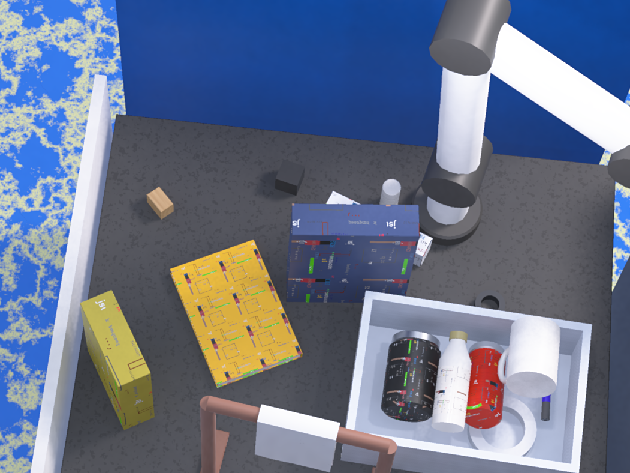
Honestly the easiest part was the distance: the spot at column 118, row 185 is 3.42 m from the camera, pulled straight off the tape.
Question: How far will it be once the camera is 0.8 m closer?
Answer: 2.62 m.

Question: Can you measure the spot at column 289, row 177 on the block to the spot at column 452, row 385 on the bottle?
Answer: 0.51 m.

